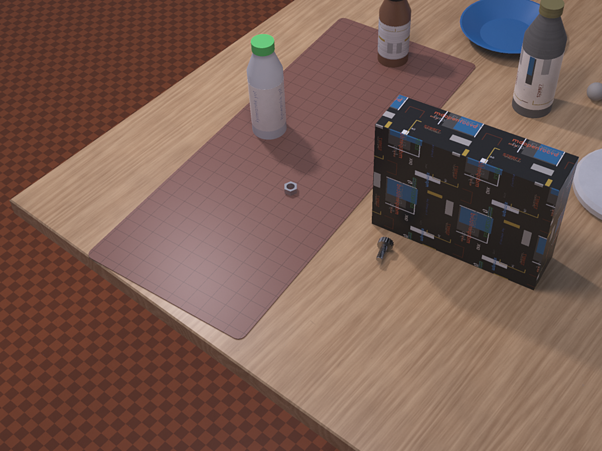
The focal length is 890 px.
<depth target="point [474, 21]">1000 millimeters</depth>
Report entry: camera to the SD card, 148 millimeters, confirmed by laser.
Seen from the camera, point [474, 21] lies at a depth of 1000 millimeters.
